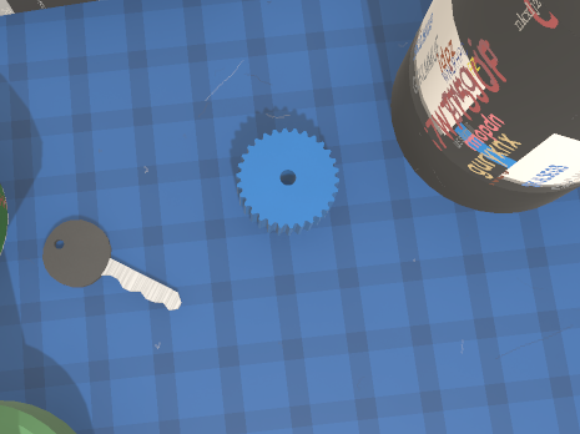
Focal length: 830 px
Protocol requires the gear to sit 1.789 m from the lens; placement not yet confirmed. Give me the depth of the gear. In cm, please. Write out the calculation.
True span ≈ 3.9 cm
Edges: (237, 182), (338, 182)
Apparent span = 338 − 237 = 101 px
Distance from the camera = focal length × true span ÷ apparent span = 830 × 3.9 ÷ 101 = 32.0 cm
